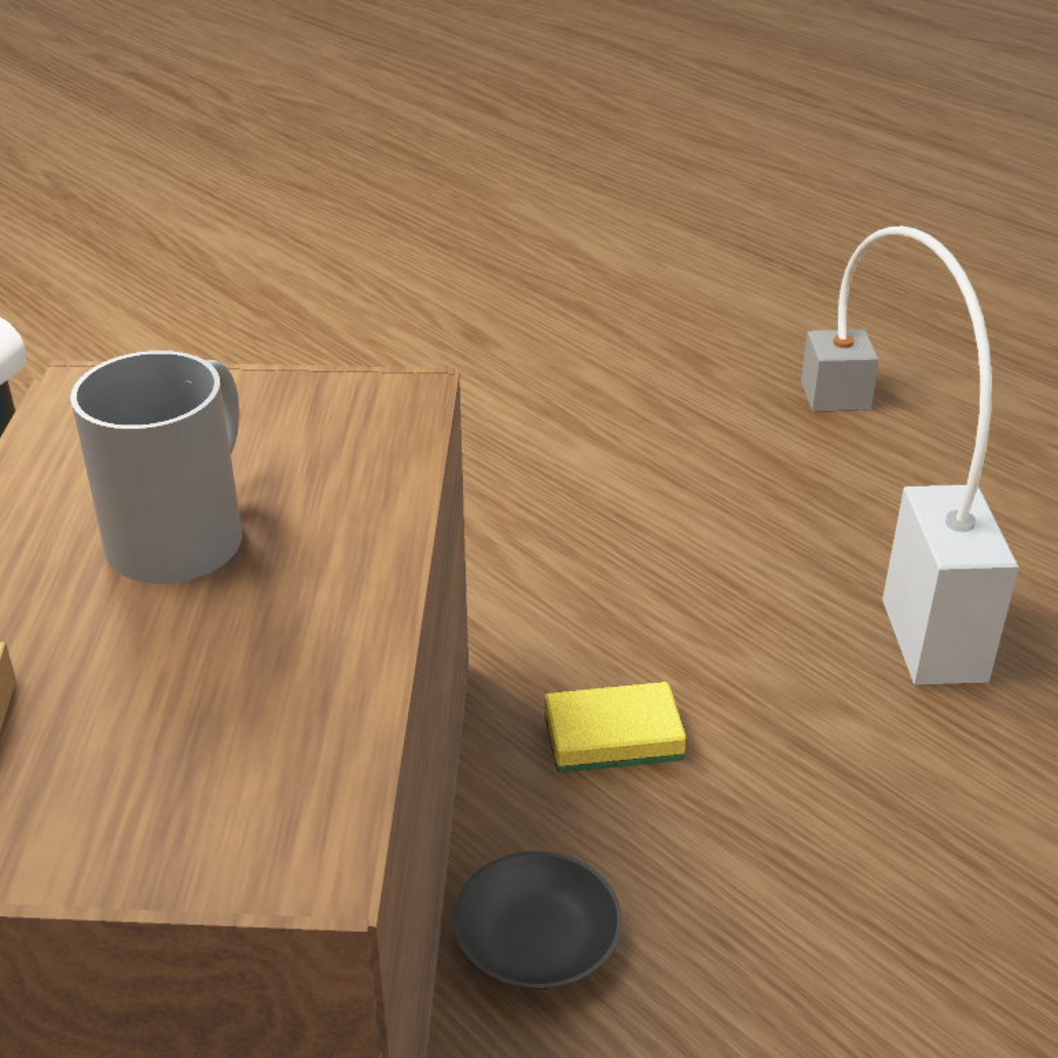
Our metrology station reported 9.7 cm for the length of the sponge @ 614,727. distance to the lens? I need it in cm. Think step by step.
Actual size ≈ 9.7 cm, as given
Edge pixels: (548, 733), (679, 720)
Apparent size = √((679 - 548)² + (733 - 720)²) = 132 px
Focal length ≈ 1490 px
Depth = focal length · actual size / apparent size = 1490 · 9.7 / 132 = 109.5 cm
